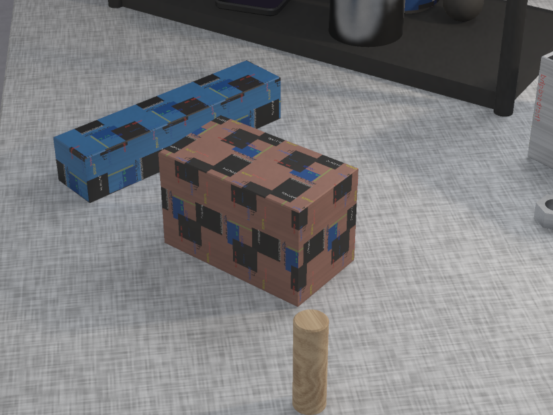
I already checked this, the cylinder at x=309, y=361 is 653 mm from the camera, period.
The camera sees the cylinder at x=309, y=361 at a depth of 653 mm.
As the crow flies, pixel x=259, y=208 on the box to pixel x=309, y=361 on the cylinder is 129 mm.
